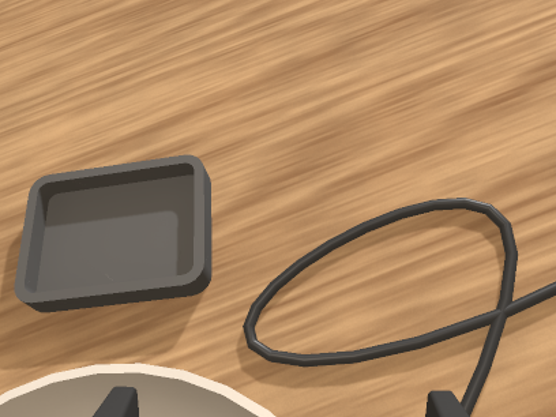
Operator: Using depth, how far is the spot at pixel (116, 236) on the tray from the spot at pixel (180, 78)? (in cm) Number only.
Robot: 10.3
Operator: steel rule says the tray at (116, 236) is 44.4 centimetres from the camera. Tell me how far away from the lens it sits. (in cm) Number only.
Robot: 44.4
